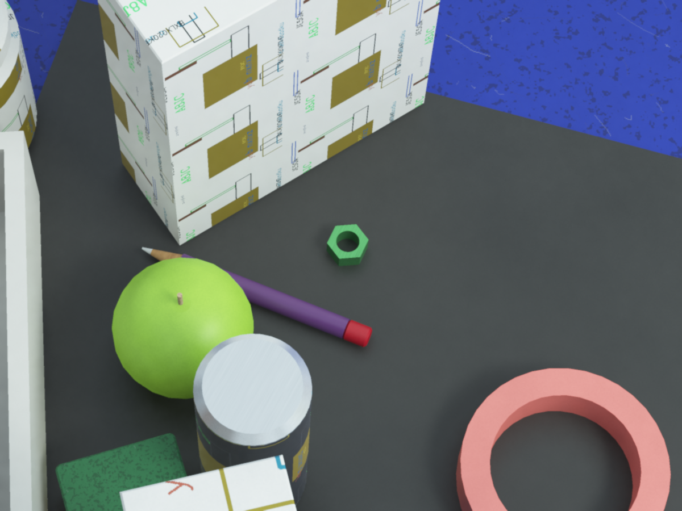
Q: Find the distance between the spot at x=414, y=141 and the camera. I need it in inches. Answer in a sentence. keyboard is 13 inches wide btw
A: It's roughly 41.3 inches from the lens.
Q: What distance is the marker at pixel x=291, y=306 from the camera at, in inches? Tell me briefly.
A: Roughly 39.2 inches.
